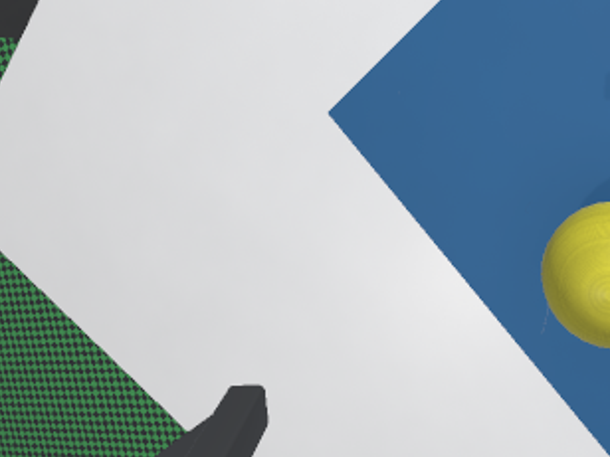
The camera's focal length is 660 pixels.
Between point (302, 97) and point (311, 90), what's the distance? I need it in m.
about 0.007 m
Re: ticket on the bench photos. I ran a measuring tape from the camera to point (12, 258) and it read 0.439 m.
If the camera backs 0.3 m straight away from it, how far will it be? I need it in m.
0.739 m
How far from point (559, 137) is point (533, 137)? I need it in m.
about 0.011 m
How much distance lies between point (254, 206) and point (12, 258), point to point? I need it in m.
about 0.168 m
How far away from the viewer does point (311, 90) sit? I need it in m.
about 0.32 m
